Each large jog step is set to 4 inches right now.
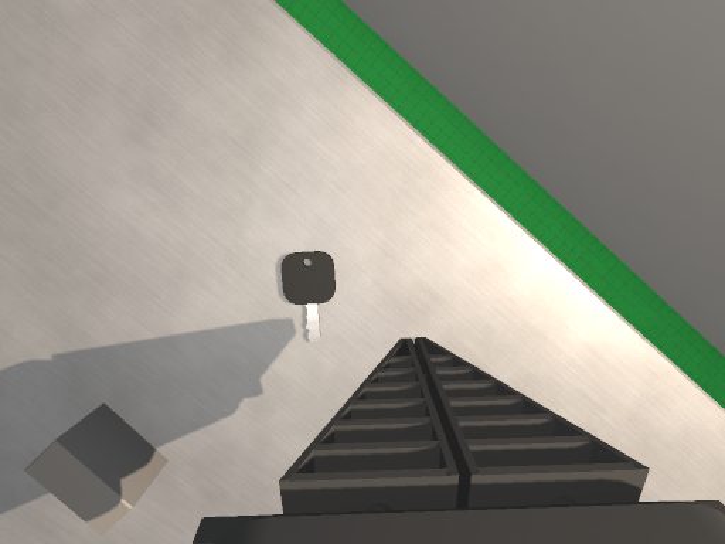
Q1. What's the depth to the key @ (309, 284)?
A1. 8 inches

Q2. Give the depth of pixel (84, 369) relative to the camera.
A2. 8 inches

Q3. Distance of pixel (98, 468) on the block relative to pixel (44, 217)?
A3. 5 inches

